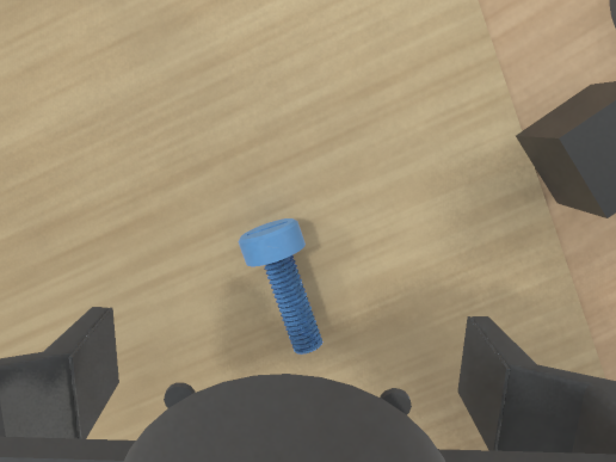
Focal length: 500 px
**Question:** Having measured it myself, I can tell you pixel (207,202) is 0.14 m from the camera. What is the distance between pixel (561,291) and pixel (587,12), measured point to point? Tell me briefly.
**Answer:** 0.075 m

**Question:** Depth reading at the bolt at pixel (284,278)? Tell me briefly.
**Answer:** The camera is 0.133 m from the bolt at pixel (284,278).

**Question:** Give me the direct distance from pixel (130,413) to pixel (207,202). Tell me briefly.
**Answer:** I get 0.071 m.

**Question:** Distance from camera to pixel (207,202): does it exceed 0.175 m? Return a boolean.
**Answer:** false

